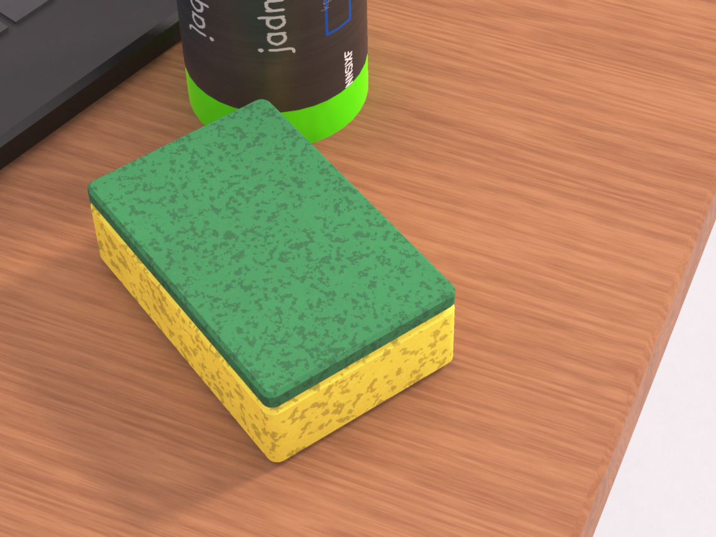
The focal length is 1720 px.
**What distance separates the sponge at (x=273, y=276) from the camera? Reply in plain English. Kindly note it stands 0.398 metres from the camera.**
The stated value is 0.398 metres.

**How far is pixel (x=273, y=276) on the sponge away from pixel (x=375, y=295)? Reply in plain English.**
I get 0.024 metres.

